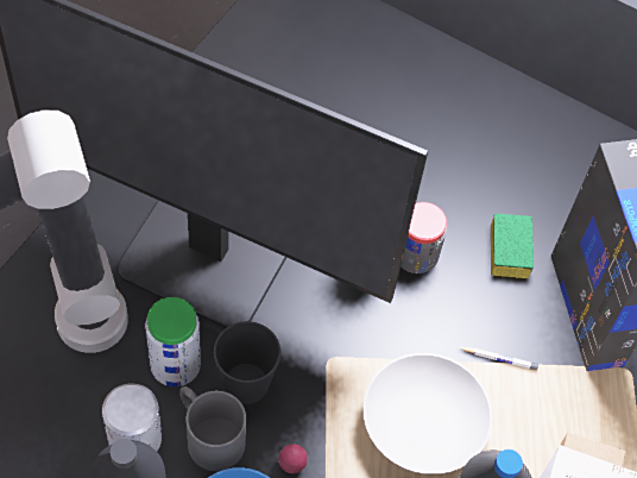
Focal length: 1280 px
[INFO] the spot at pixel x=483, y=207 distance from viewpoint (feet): 7
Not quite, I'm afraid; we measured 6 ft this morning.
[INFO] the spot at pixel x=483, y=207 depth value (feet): 6
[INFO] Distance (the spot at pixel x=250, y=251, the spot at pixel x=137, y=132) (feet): 1
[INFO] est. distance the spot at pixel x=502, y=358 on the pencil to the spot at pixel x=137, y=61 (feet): 2
